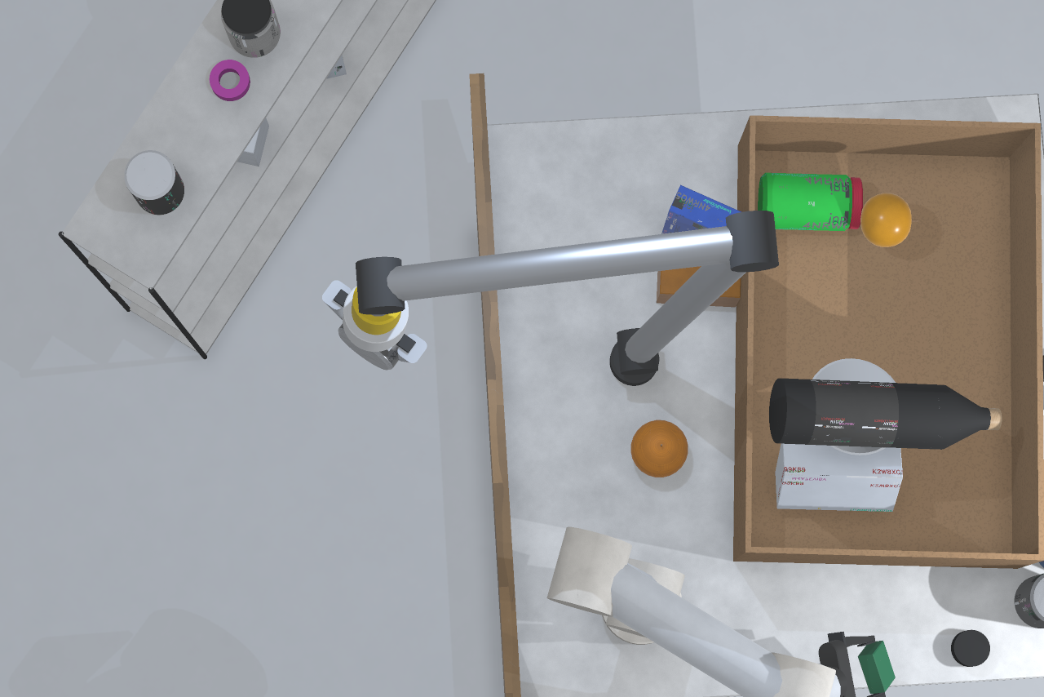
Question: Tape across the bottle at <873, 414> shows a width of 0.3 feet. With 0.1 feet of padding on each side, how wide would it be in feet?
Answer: 0.5

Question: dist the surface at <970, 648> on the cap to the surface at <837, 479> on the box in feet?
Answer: 1.1

